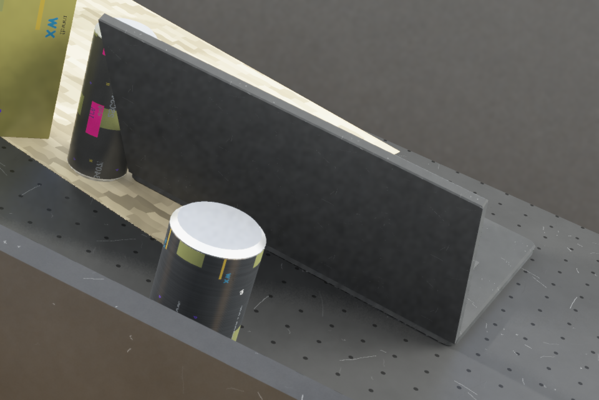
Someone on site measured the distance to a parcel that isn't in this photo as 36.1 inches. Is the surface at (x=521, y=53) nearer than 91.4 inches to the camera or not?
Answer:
yes
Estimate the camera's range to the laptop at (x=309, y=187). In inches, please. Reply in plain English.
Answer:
About 37.9 inches.
